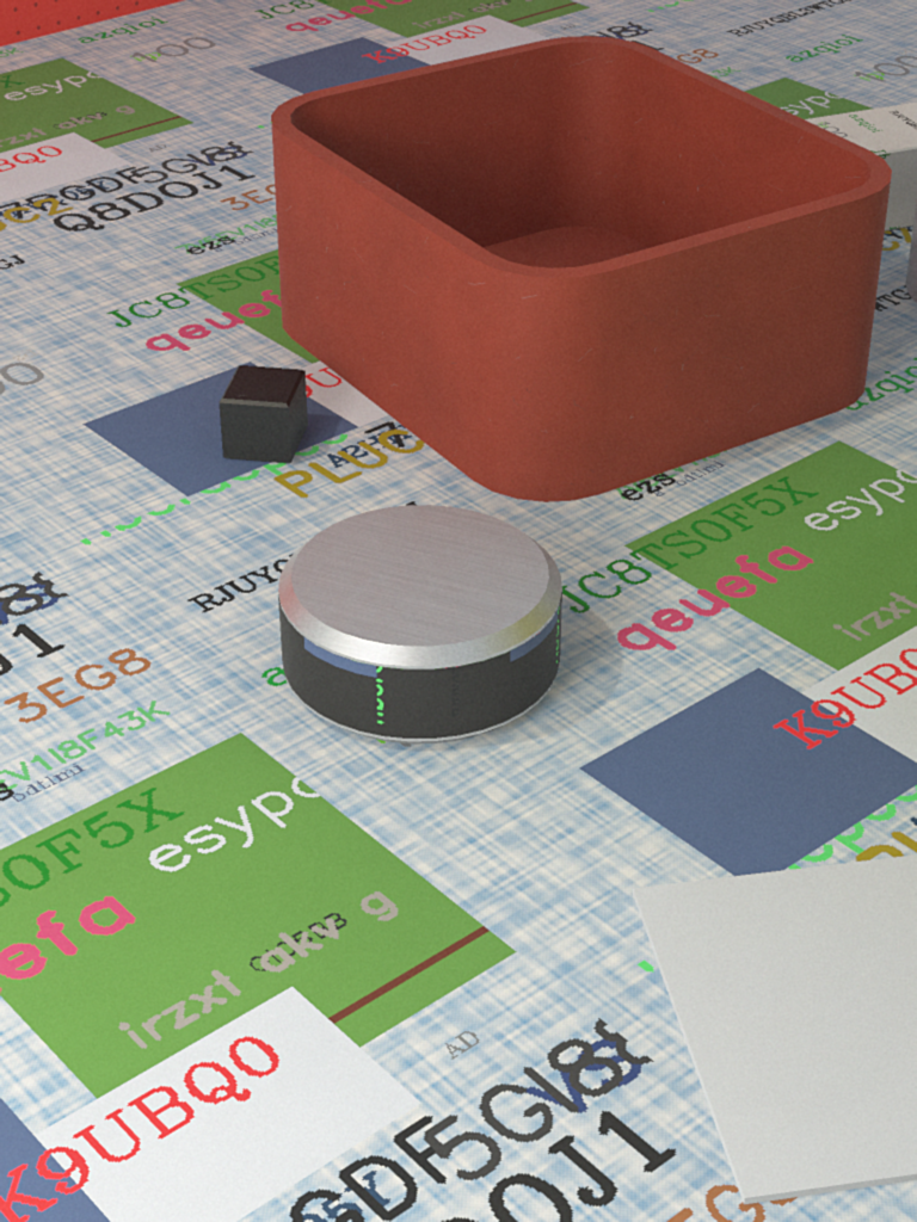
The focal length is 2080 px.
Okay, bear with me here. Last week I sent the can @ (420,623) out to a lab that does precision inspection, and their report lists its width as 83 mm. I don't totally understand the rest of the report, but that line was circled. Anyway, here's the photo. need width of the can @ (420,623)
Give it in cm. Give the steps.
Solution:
True span ≈ 8.3 cm (your figure)
There's nothing to calculate: the width is 8.3 cm.
